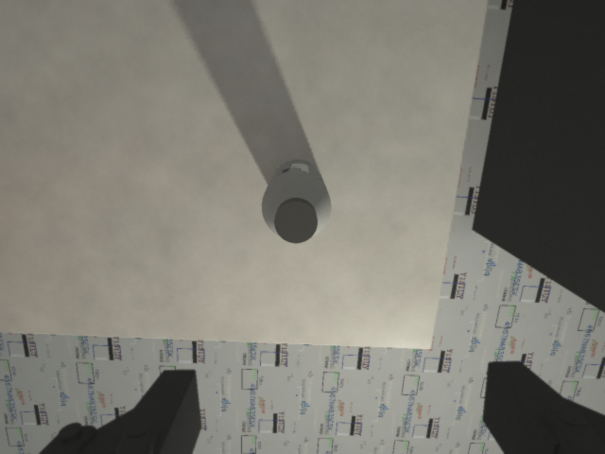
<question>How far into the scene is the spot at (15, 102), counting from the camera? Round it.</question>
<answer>38 centimetres</answer>
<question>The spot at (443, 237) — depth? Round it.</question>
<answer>42 centimetres</answer>
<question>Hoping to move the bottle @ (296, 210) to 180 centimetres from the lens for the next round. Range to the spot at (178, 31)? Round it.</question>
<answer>36 centimetres</answer>
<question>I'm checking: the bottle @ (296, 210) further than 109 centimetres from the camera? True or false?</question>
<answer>False</answer>
